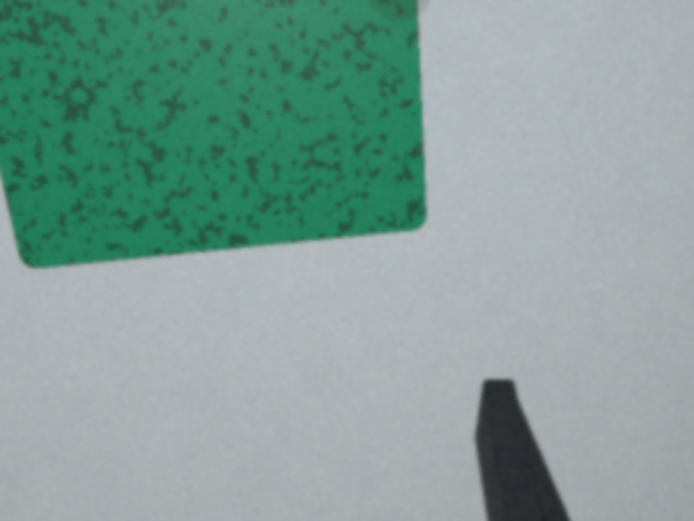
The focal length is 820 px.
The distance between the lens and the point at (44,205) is 42.3 centimetres.
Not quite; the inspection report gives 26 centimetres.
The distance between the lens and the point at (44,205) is 26 centimetres.
